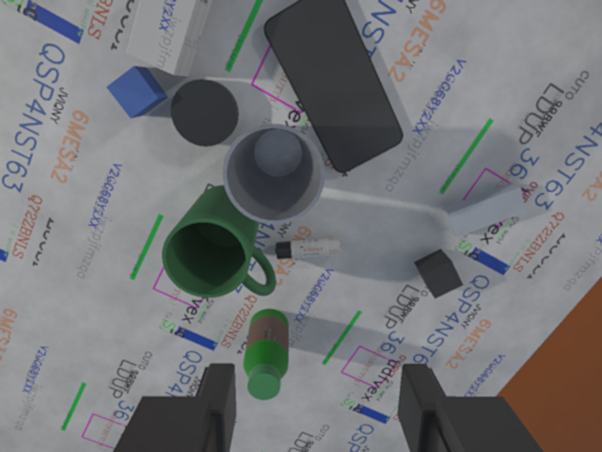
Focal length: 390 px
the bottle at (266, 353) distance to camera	37.1 cm
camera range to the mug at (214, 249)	39.7 cm
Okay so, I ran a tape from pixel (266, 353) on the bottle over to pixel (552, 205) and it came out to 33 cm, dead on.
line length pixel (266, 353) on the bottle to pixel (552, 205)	33 cm
